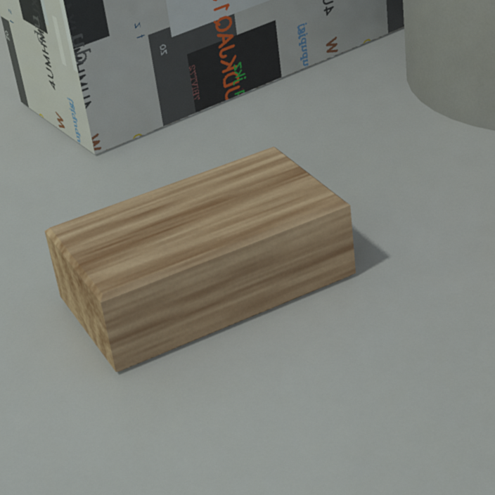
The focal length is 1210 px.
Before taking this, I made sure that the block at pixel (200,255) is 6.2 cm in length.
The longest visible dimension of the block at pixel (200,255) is 6.2 cm.
